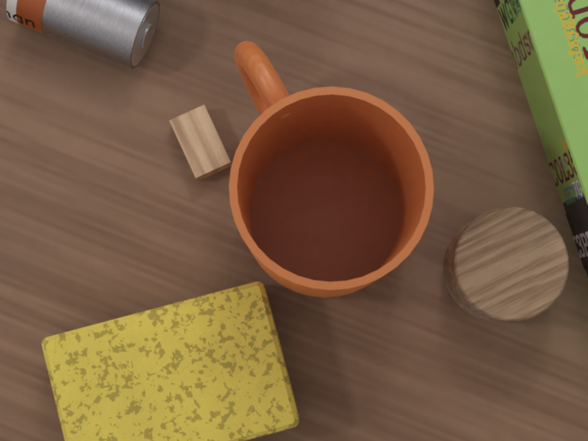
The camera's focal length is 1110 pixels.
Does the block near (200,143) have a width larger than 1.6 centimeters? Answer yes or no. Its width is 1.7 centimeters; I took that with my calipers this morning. Yes
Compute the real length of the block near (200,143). 3 centimeters
